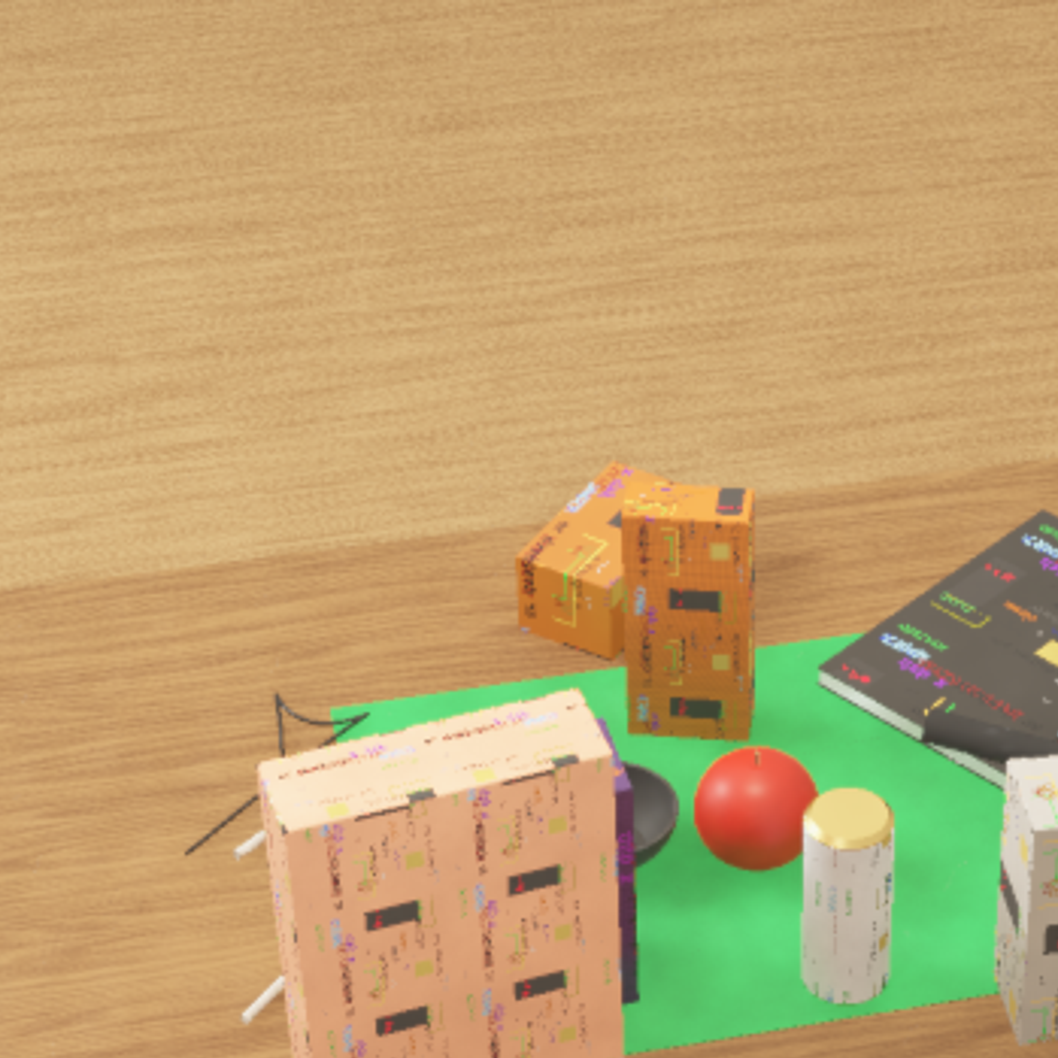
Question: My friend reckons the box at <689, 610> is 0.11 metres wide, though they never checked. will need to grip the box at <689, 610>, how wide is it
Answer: 0.08 metres

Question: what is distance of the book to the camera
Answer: 2.26 metres

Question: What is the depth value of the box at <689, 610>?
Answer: 2.13 metres

